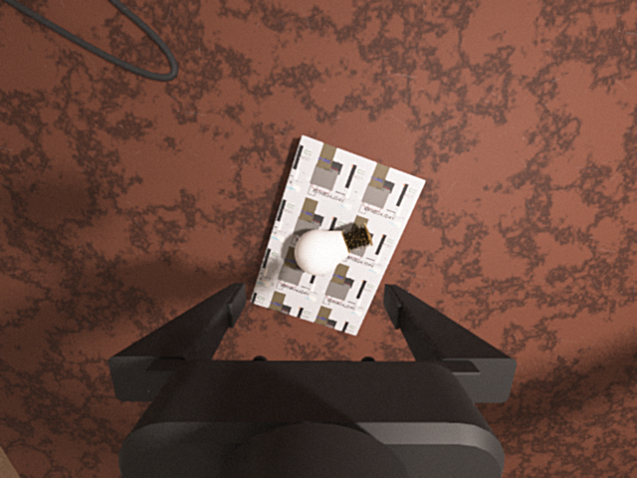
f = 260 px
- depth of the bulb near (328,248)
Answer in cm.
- Approx. 25 centimetres.
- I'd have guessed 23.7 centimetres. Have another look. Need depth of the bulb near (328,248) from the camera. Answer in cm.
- Approx. 25 centimetres.
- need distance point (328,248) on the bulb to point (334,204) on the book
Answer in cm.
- Approx. 5.5 centimetres.
